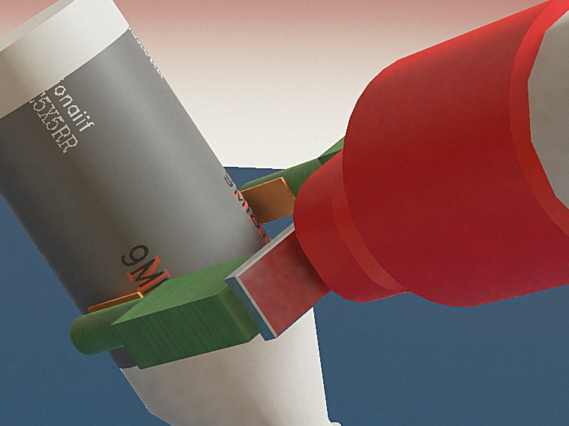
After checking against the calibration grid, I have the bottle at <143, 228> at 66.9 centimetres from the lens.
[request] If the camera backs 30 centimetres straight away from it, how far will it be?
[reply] 96.9 centimetres
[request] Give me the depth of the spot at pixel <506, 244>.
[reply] 53.7 centimetres
